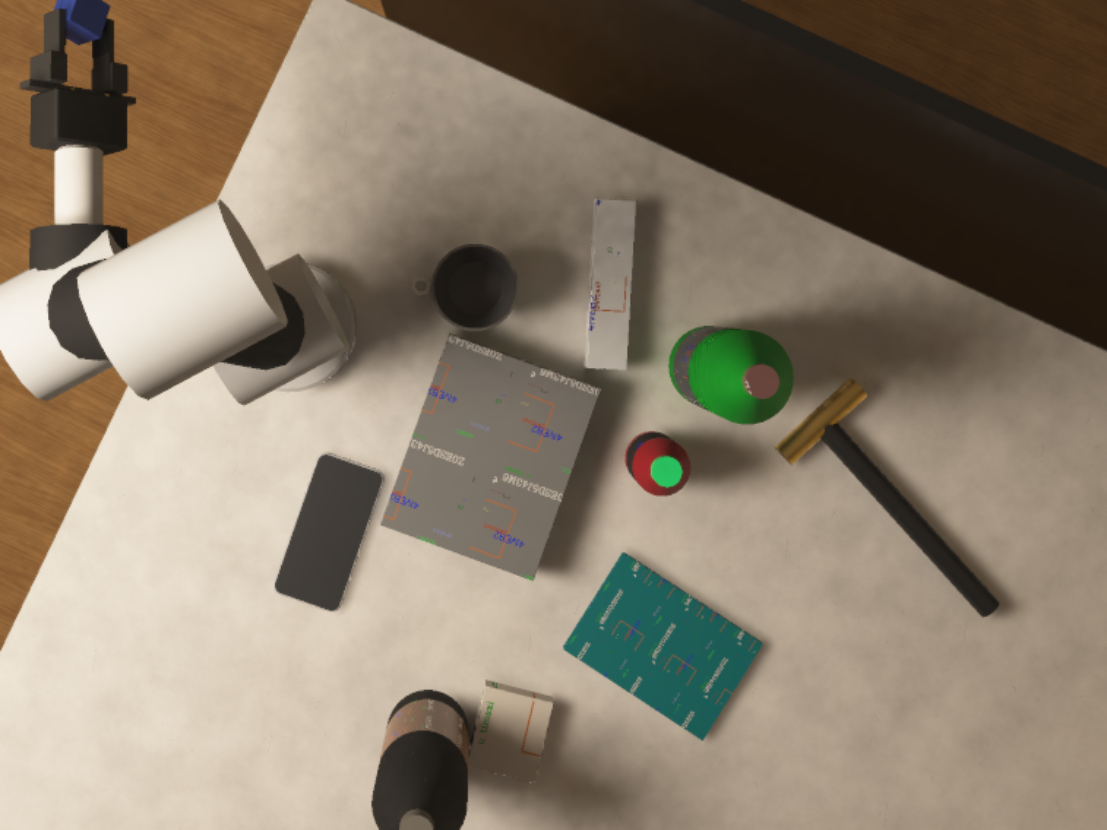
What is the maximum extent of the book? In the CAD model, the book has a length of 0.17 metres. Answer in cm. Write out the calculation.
Actual size ~ 17.0 cm (as stated)
Answer: 17.0 cm
